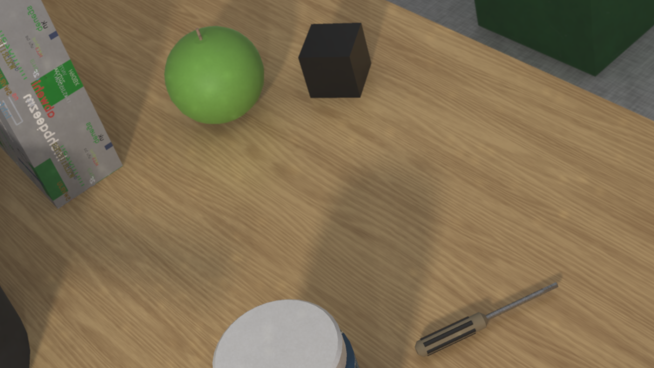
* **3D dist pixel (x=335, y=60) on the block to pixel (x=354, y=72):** 18 millimeters
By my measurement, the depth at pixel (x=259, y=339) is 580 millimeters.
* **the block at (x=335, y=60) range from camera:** 834 millimeters
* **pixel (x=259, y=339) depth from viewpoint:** 580 millimeters
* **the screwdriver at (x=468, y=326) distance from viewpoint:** 665 millimeters
